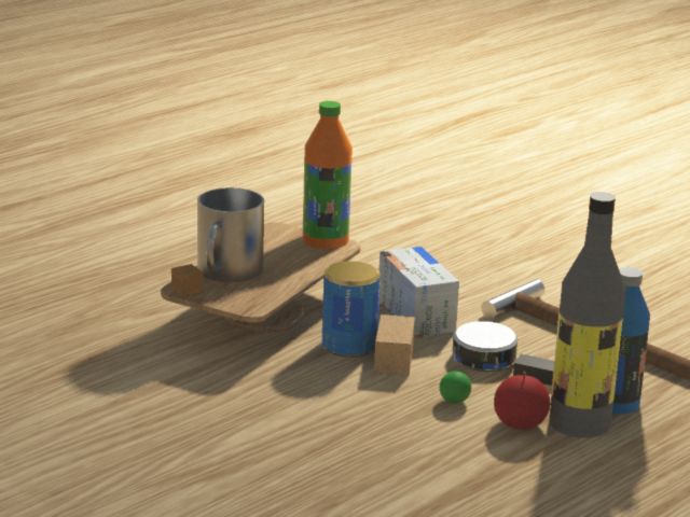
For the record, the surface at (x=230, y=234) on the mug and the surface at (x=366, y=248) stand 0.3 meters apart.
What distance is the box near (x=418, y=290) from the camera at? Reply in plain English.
The box near (x=418, y=290) is at a depth of 1.8 meters.

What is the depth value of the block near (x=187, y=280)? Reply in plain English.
Measured from the camera, the block near (x=187, y=280) is 1.7 meters away.

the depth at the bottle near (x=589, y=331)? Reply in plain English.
Along the camera's viewing axis, the bottle near (x=589, y=331) is 1.6 meters out.

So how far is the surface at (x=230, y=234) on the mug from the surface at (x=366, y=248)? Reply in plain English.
The surface at (x=230, y=234) on the mug and the surface at (x=366, y=248) are 0.3 meters apart.

